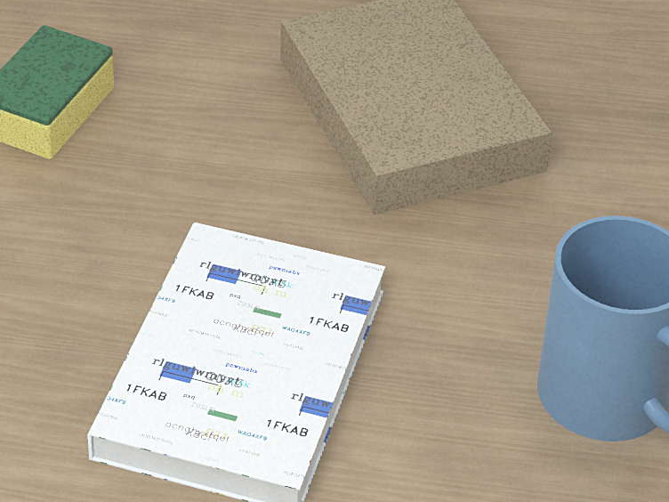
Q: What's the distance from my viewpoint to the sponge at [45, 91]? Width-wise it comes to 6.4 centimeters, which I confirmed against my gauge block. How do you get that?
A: Physical size ≈ 6.4 cm, as given
Endpoints: (10, 59), (82, 122)
Size in pixels = √((82 − 10)² + (122 − 59)²) = 96 px
Focal length ≈ 2050 px
Depth = focal length × physical size / size in pixels = 2050 × 6.4 / 96 = 136.7 cm
